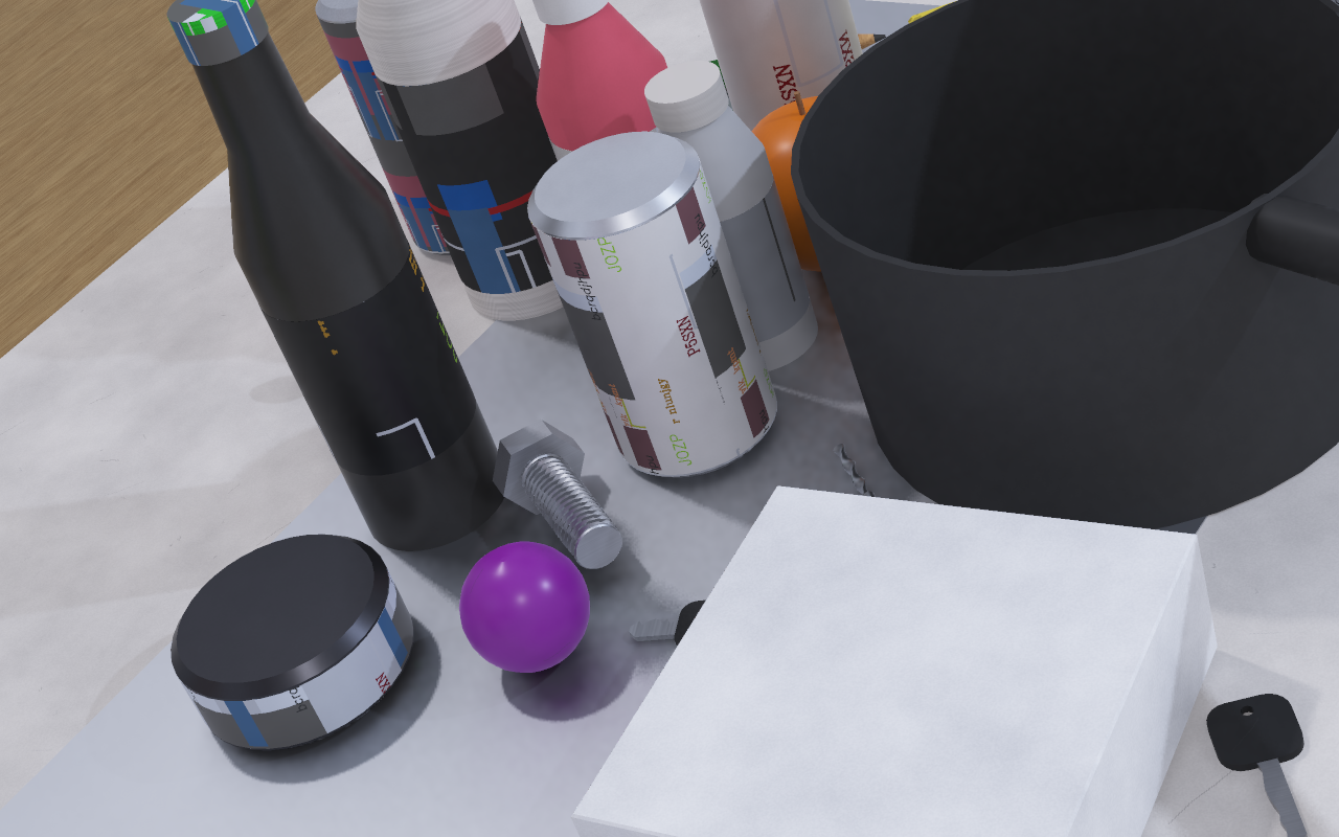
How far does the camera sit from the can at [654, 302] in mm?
780
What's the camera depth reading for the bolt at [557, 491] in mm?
811
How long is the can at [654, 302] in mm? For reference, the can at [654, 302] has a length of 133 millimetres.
133
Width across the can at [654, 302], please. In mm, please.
64
